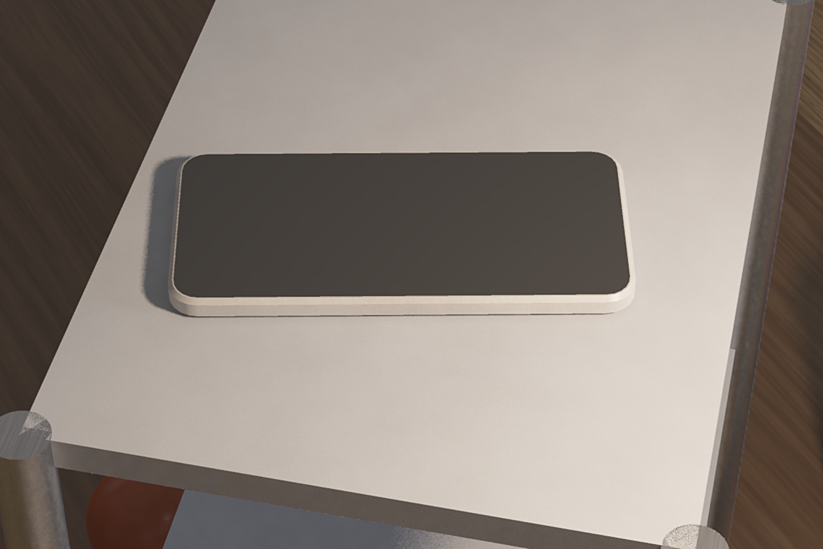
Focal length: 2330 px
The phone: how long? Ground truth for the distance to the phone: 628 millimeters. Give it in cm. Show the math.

Distance: about 62.8 cm (given)
Edge pixels: (172, 235), (630, 232)
Size in pixels = sqrt((630 - 172)^2 + (235 - 232)^2) = 458 px
Physical size = distance * size in pixels / focal length = 62.8 * 458 / 2330 = 12.3 cm
